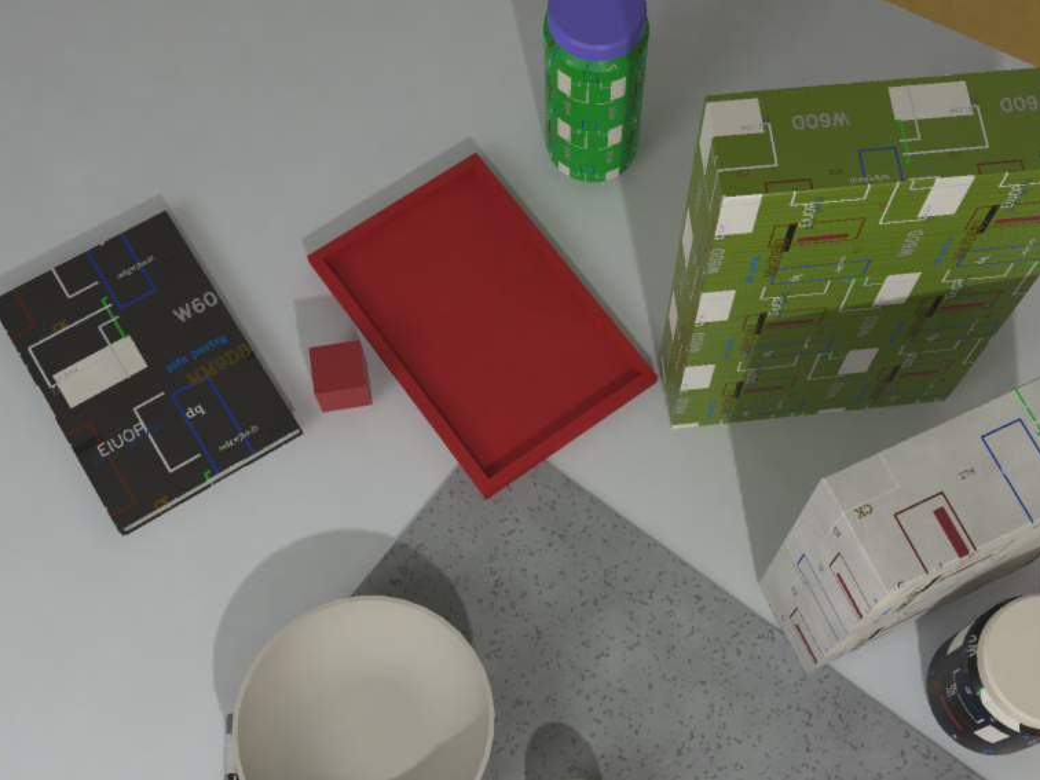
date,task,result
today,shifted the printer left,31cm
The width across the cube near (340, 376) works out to 3cm.
